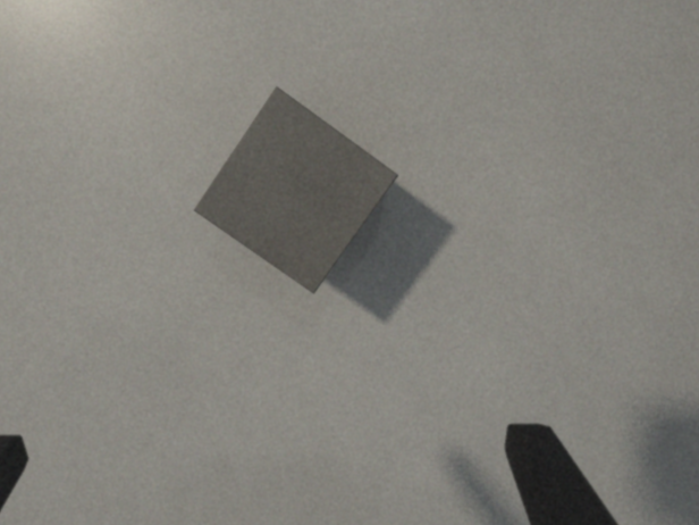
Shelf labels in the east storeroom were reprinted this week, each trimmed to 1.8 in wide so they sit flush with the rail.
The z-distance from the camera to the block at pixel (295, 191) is 7.5 in.
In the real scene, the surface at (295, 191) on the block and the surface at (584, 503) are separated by 5.5 in, point to point.
